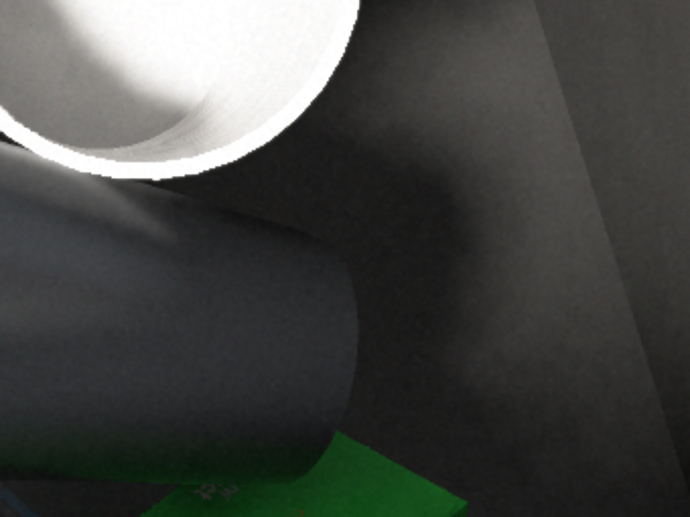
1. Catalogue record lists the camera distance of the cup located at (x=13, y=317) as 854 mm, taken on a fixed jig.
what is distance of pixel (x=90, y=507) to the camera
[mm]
984
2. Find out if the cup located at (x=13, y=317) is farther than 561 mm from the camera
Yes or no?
Yes
